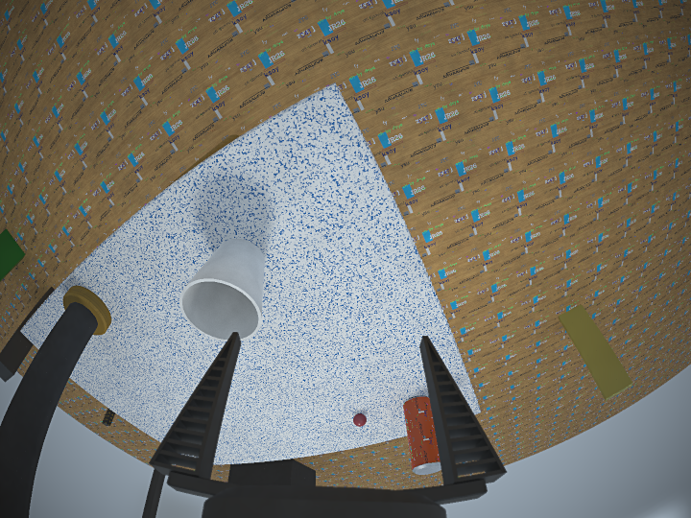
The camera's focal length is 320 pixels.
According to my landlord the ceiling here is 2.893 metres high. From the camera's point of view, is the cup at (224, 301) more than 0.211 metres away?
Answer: Yes.
